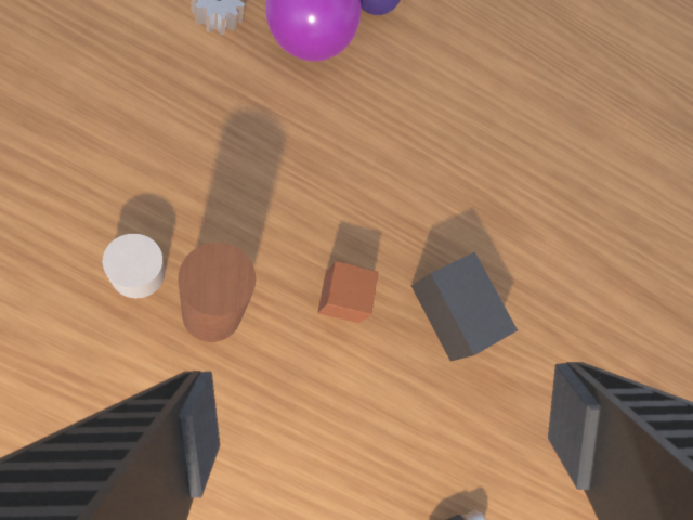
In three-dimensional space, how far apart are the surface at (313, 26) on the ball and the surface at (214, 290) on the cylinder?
approx. 199 mm
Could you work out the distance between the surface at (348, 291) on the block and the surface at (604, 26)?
approx. 378 mm
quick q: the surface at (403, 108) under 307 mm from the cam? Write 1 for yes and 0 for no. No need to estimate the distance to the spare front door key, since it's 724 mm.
0
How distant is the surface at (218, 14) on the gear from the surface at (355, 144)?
approx. 131 mm
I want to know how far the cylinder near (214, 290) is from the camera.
approx. 251 mm
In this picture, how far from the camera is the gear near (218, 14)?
approx. 376 mm
